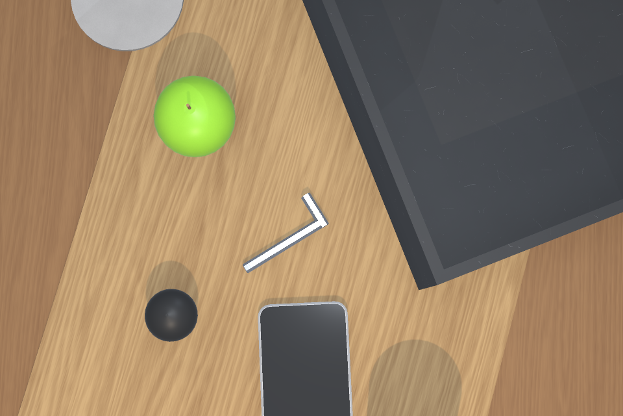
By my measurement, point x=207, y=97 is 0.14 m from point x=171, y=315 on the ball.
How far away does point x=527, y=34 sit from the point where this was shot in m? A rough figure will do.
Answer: 0.63
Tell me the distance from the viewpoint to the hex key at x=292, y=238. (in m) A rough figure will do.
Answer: 0.61
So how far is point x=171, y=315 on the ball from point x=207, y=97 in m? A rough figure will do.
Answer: 0.14
